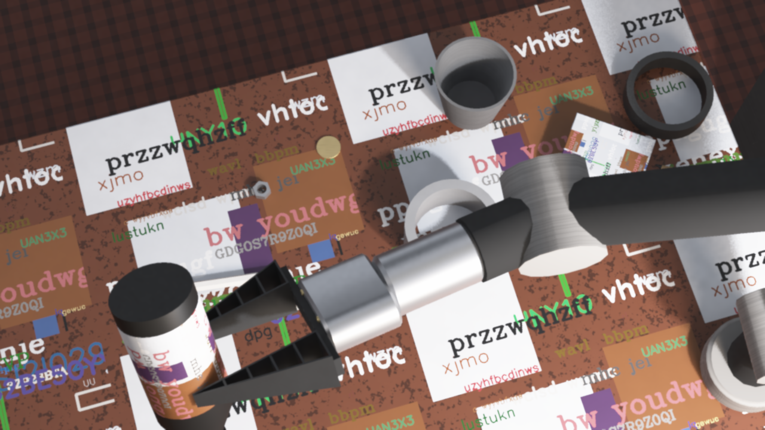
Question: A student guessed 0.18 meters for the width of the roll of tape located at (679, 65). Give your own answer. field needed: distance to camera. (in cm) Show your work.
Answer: Physical span ≈ 9.0 cm
Edges: (628, 75), (707, 115)
Span in the image = √((707 - 628)² + (115 - 75)²) = 89 px
Focal length ≈ 1380 px
Depth = focal length · physical span / span in the image = 1380 · 9.0 / 89 = 139.6 cm
